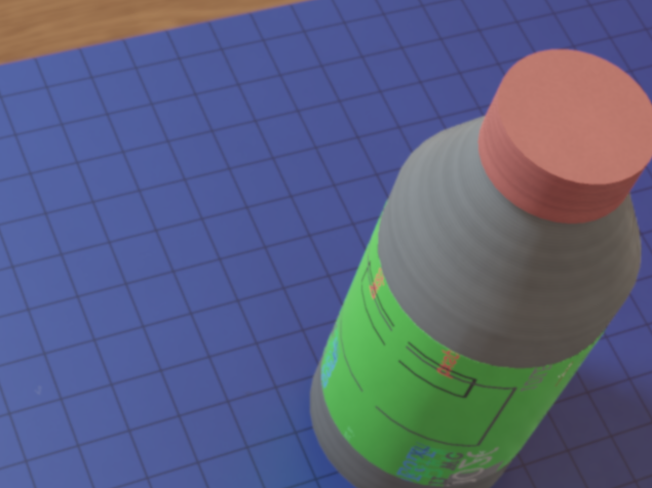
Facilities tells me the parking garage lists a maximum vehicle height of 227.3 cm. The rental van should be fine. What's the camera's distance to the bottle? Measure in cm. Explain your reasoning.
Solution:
Actual span ≈ 5.0 cm
Endpoints: (384, 207), (590, 349)
Apparent span = √((590 - 384)² + (349 - 207)²) = 250 px
Focal length ≈ 1620 px
Distance from the camera = focal length · actual span / apparent span = 1620 · 5.0 / 250 = 32.4 cm
